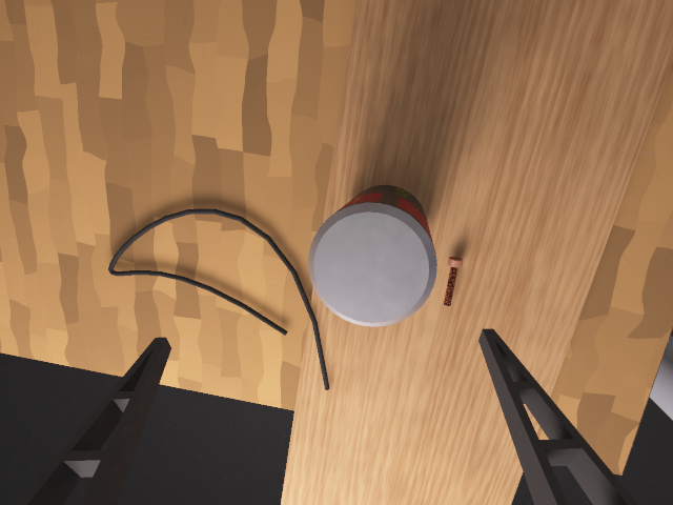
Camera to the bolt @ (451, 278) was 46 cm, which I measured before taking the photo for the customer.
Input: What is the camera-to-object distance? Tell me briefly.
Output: That's given as 46 cm.
